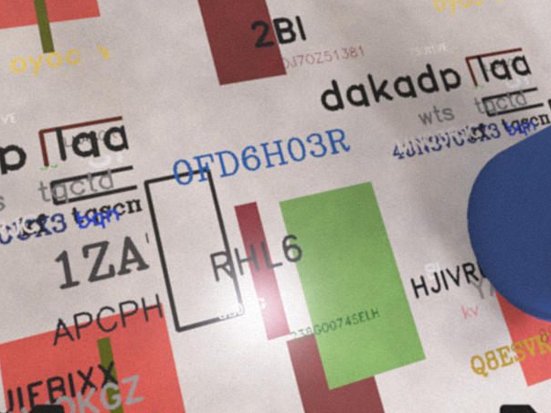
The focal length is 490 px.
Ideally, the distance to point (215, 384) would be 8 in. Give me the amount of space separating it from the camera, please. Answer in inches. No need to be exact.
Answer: Roughly 7 in
